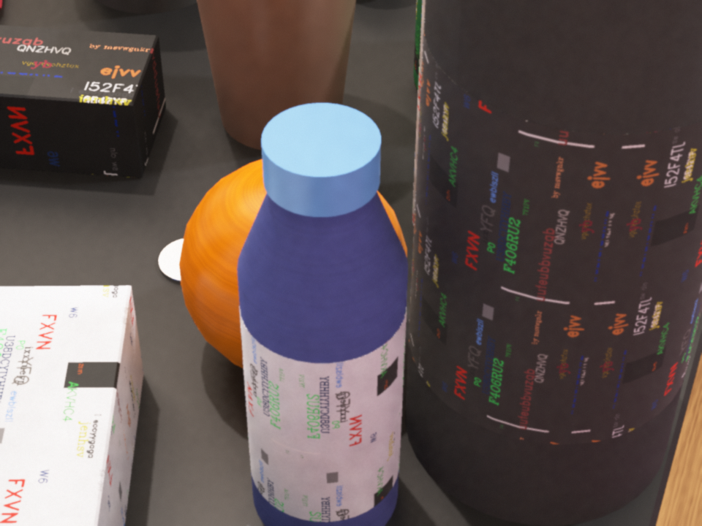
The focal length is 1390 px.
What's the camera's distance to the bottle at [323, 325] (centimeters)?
36

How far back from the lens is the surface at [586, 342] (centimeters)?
37.8

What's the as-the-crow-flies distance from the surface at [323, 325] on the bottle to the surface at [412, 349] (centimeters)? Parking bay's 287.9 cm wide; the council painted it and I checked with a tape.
7.7

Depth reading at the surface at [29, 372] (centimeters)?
42.3

